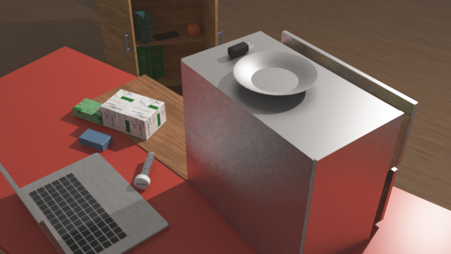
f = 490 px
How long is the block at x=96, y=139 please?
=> roughly 3.3 in
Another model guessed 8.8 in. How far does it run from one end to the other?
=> roughly 3.3 in
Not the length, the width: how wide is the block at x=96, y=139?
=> roughly 1.9 in
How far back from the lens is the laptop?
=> roughly 44.7 in
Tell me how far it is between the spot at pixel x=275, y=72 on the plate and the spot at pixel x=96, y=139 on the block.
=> roughly 22.9 in
